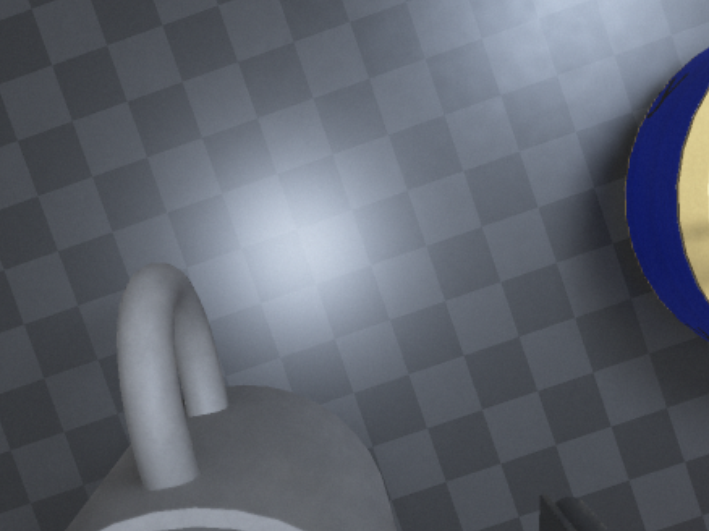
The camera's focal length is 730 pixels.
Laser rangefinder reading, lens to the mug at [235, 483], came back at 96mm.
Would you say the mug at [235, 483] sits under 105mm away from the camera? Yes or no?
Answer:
Yes
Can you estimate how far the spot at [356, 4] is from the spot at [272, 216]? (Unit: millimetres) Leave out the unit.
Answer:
45
